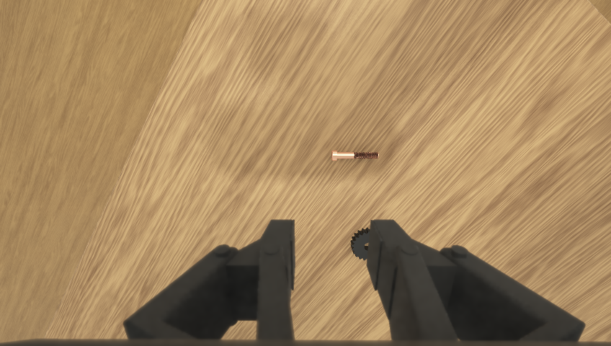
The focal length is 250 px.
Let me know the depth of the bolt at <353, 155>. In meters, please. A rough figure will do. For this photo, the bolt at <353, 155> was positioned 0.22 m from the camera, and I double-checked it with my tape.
0.22 m
